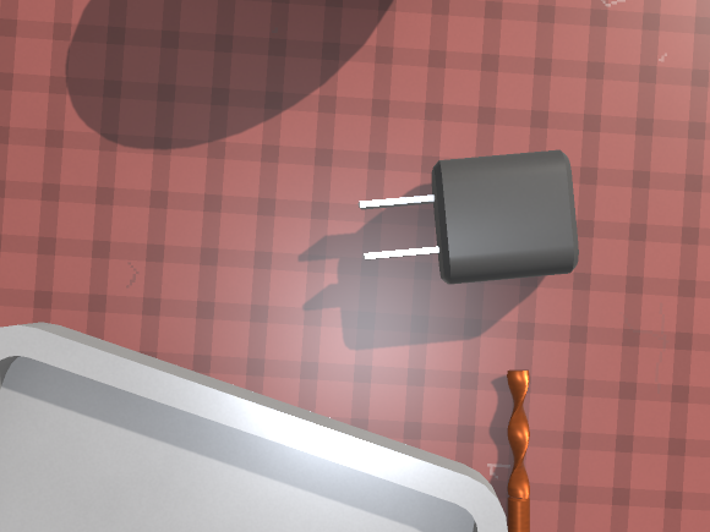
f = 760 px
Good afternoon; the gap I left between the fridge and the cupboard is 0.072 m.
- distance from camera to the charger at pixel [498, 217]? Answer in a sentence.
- The z-distance from the camera to the charger at pixel [498, 217] is 0.176 m.
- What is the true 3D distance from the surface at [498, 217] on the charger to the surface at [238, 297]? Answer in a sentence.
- The direct distance between the surface at [498, 217] on the charger and the surface at [238, 297] works out to 0.072 m.
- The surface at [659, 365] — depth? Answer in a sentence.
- Seen from the camera, the surface at [659, 365] lies at a depth of 0.196 m.
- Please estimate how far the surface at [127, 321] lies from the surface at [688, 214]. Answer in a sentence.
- Measured point to point, the surface at [127, 321] and the surface at [688, 214] are 0.151 m apart.
